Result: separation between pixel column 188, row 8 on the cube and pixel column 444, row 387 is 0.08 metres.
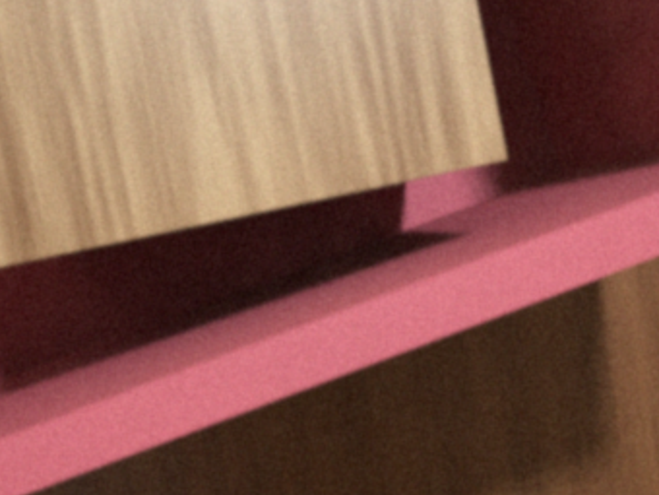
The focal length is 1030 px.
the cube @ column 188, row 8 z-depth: 0.097 metres.
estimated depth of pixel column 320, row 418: 0.155 metres.
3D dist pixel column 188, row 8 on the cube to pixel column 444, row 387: 0.08 metres.
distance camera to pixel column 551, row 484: 0.159 metres.
